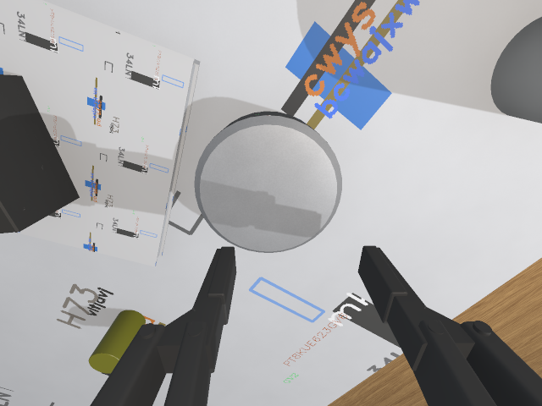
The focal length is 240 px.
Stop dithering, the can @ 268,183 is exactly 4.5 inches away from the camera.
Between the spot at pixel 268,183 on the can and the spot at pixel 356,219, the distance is 3 inches.
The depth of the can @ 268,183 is 4.5 inches.
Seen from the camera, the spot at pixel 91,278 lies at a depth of 6.9 inches.
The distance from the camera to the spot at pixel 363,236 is 6.5 inches.
